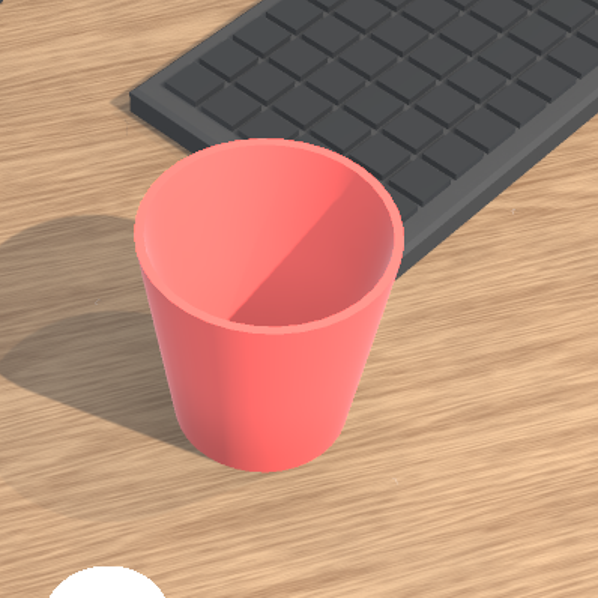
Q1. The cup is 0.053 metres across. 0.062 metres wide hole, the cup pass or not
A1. Yes

